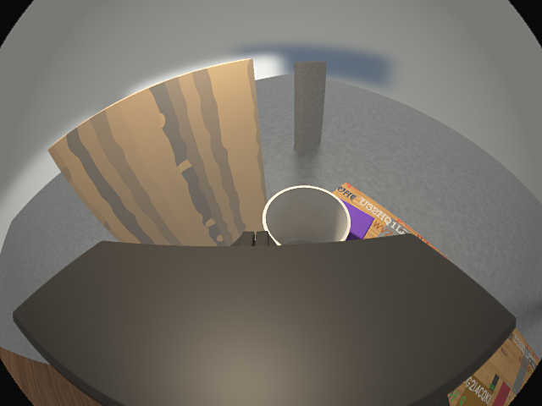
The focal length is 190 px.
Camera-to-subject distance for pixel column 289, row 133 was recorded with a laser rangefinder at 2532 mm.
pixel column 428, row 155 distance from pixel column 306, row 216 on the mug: 3027 mm
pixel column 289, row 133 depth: 2532 mm
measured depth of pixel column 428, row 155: 2146 mm
